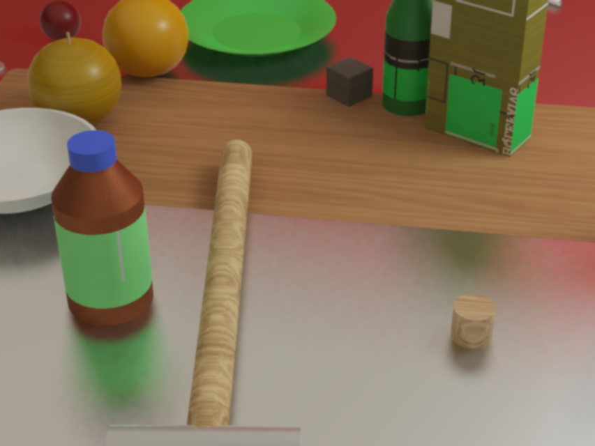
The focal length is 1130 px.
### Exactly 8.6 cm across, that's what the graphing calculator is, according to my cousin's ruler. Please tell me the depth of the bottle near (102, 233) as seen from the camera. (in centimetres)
72

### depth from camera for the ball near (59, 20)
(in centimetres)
109.2

